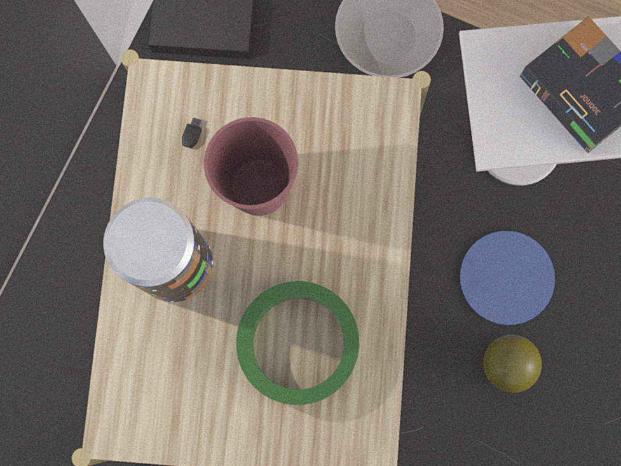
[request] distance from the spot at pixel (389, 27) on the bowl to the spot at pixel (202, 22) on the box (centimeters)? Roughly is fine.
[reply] approx. 20 centimeters
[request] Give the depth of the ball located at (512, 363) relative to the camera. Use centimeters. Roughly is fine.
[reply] approx. 92 centimeters
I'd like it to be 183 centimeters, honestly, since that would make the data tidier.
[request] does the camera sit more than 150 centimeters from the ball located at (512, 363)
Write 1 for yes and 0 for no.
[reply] 0
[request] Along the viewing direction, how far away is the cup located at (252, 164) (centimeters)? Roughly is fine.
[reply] approx. 83 centimeters
